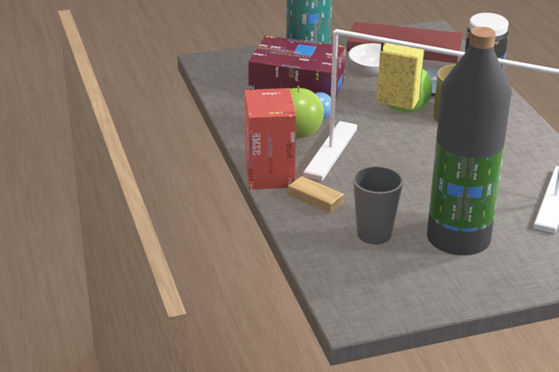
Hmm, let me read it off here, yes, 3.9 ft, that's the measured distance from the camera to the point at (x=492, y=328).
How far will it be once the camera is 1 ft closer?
That comes to 2.9 ft.
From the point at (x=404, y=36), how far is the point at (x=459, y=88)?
It comes to 1.7 ft.
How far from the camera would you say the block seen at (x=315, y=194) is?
The camera is 4.4 ft from the block seen at (x=315, y=194).
